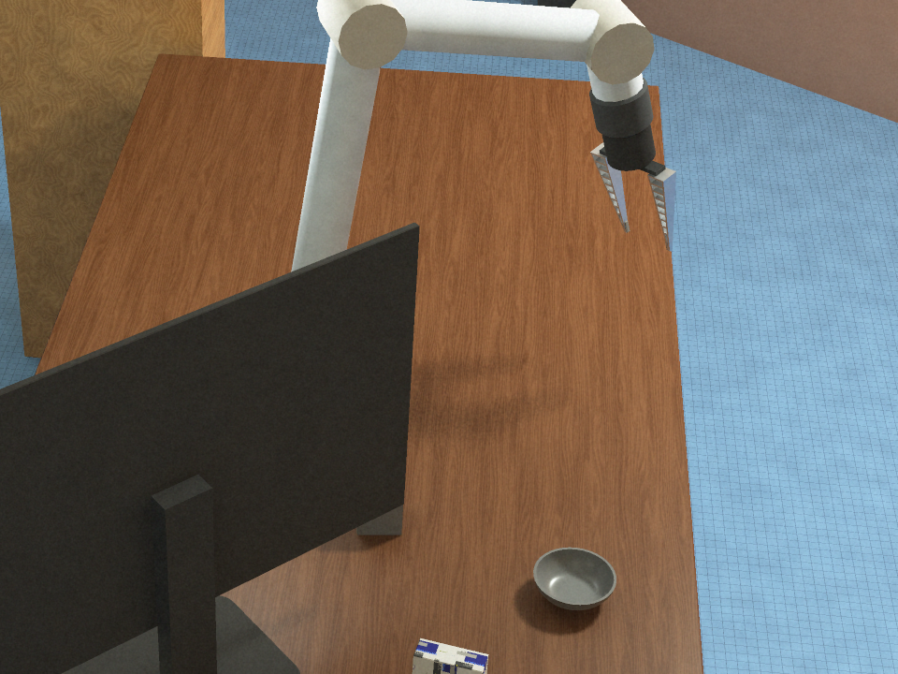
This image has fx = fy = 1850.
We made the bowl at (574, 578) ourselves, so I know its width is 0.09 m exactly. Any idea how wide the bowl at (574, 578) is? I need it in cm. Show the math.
True span ≈ 9.0 cm (given)
There's nothing to calculate: the width is 9.0 cm.
